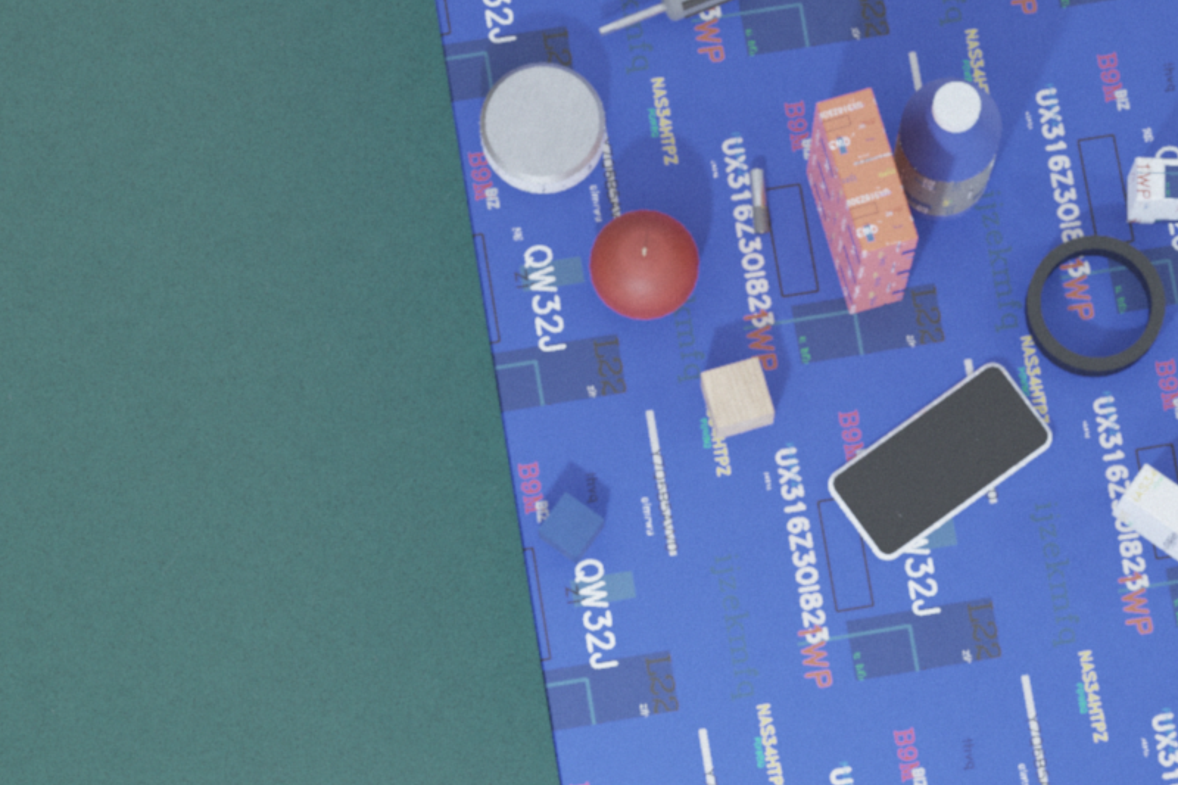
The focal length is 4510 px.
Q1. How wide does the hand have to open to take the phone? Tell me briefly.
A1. roughly 0.07 m

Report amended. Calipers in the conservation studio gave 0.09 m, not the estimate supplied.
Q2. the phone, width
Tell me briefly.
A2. 0.09 m wide.

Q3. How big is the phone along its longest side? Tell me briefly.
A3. 0.19 m end to end.

